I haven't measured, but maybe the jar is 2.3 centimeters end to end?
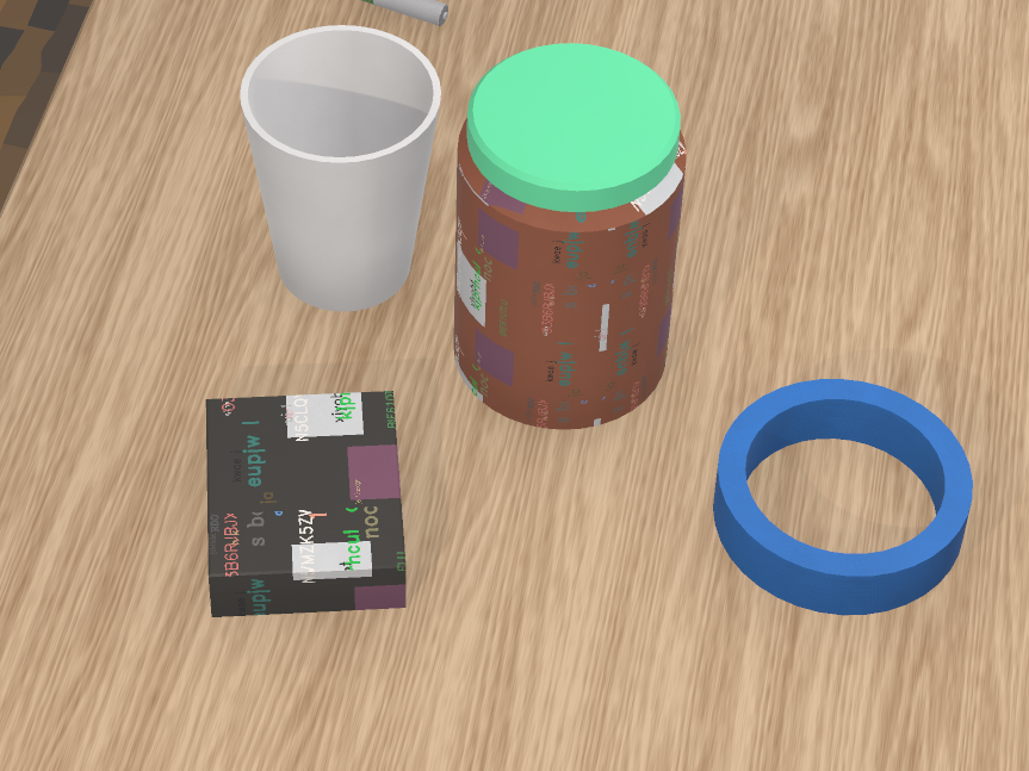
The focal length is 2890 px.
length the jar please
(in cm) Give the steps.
Depth ≈ 111.2 cm
Edge pixels: (550, 428), (580, 45)
Size in pixels = √((580 − 550)² + (428 − 45)²) = 384 px
True size = depth × size in pixels ÷ focal length = 111.2 × 384 ÷ 2890 = 14.8 cm
